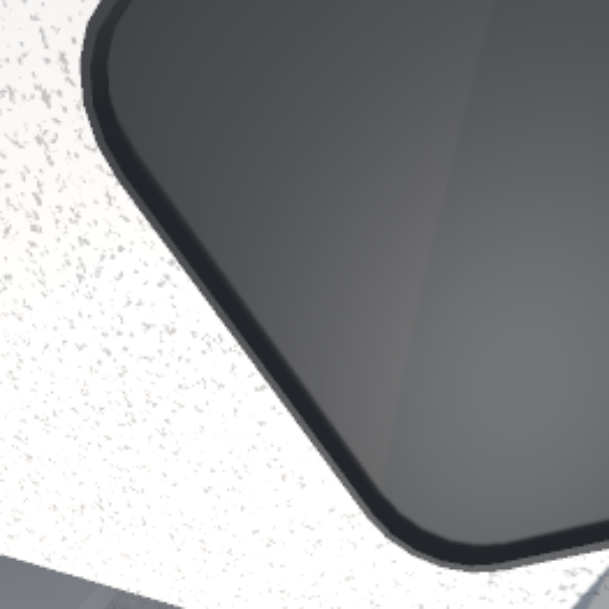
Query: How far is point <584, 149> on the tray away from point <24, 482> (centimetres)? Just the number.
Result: 37.8
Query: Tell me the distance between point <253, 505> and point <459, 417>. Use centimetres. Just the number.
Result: 13.7
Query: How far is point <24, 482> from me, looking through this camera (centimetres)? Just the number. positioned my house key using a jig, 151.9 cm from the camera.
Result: 46.9
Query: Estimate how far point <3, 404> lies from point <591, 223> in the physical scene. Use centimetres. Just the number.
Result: 33.3
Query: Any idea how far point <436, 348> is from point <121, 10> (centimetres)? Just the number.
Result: 16
